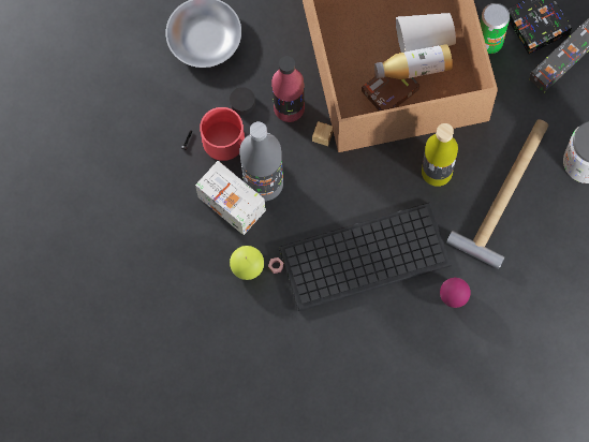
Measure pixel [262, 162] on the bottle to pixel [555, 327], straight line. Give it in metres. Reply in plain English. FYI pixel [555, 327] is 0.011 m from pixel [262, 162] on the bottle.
Roughly 0.64 m. The 0.011 m figure must have the wrong number or unit.
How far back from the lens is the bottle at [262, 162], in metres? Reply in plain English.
Its depth is about 3.17 m.
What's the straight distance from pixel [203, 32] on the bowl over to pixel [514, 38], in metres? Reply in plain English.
Roughly 0.61 m in a straight line.
